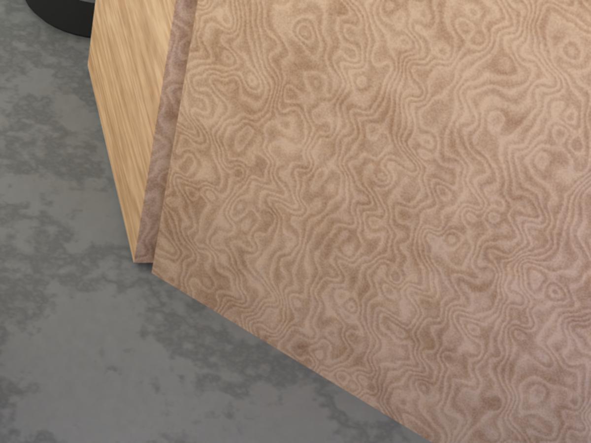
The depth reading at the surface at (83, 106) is 1.045 meters.
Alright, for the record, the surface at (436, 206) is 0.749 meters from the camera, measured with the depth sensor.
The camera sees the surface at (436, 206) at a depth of 0.749 meters.
